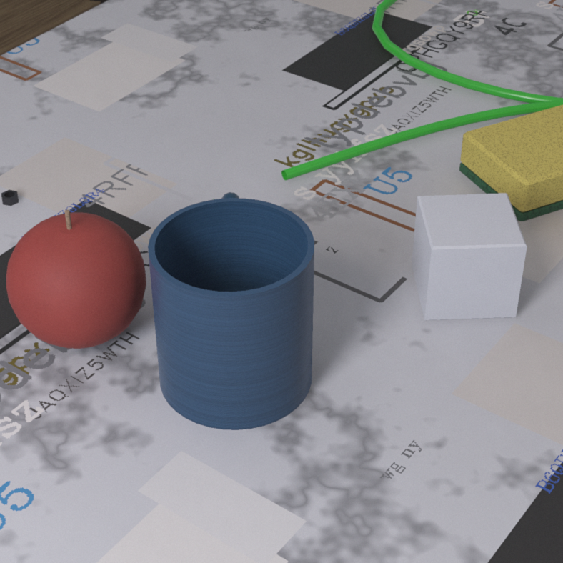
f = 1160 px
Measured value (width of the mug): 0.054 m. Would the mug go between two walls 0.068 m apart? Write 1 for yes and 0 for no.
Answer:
1
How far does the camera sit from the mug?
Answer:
0.382 m
